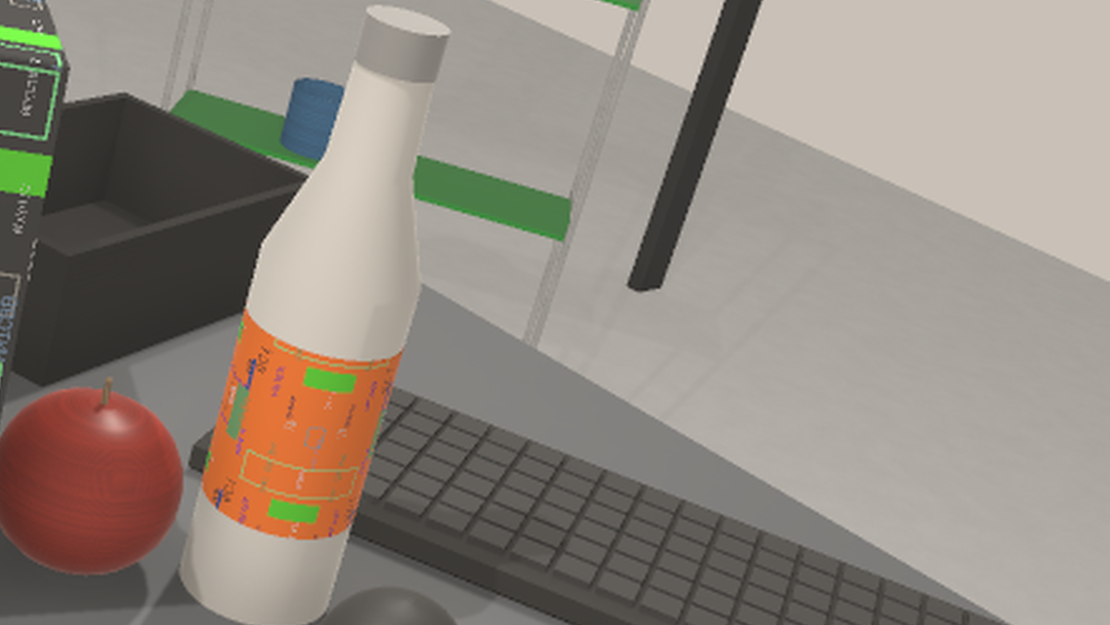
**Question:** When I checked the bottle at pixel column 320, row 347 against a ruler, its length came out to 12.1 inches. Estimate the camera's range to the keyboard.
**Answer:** 39.8 inches

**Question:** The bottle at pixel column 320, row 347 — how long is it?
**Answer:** 12.1 inches

